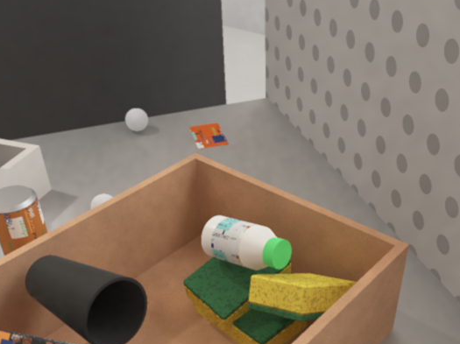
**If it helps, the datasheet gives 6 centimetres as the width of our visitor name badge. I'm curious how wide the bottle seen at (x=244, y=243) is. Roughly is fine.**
approx. 4 centimetres

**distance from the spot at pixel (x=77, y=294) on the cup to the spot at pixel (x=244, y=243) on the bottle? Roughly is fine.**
approx. 17 centimetres

